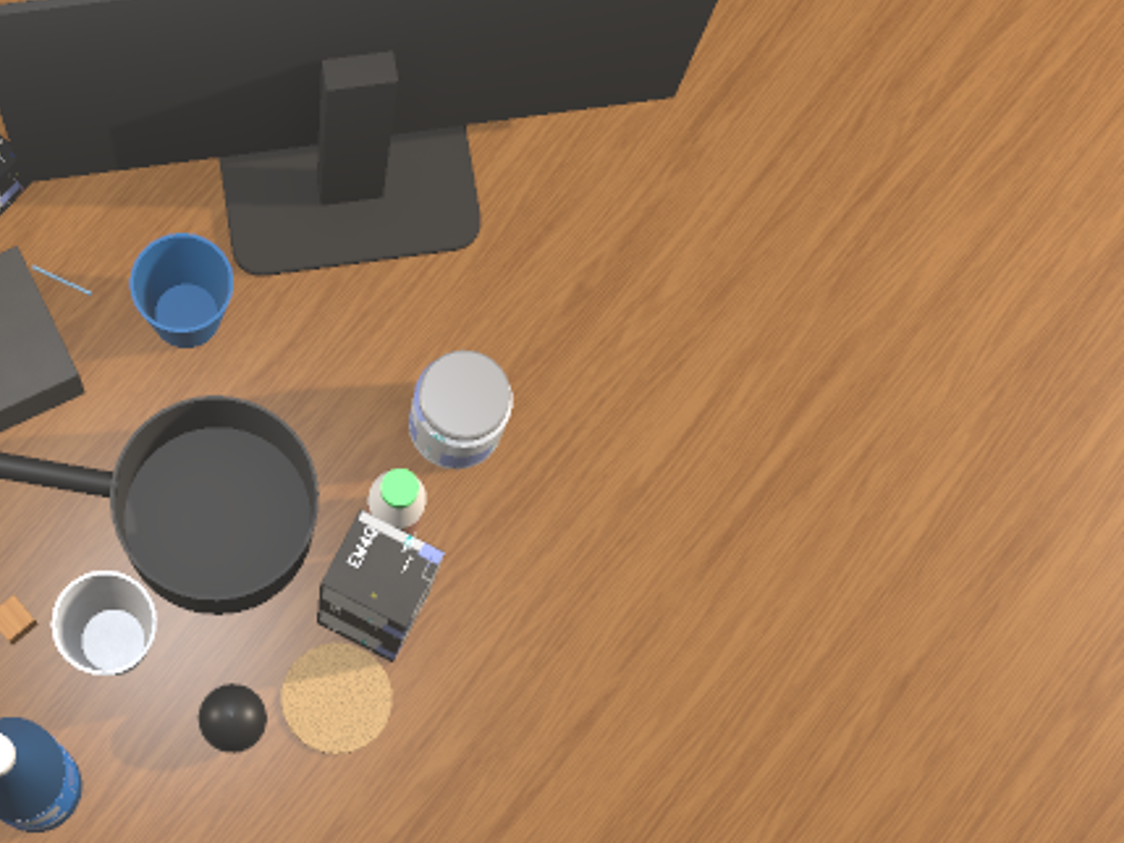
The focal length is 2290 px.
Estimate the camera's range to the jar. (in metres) 1.86m
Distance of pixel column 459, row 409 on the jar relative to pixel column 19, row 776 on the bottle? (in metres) 0.47m
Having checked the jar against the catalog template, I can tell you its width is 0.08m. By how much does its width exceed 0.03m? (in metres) 0.05m
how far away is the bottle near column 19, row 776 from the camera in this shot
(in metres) 1.7m
